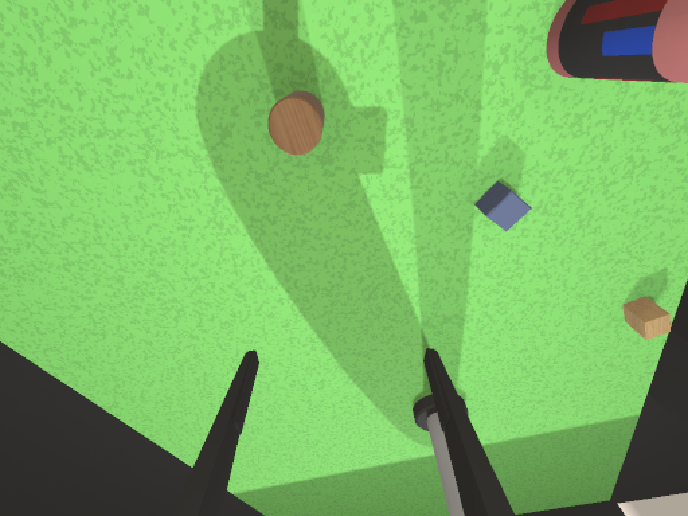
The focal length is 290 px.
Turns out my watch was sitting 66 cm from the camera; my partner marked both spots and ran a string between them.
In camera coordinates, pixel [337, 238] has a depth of 31.9 cm.
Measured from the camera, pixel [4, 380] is 171.9 cm away.
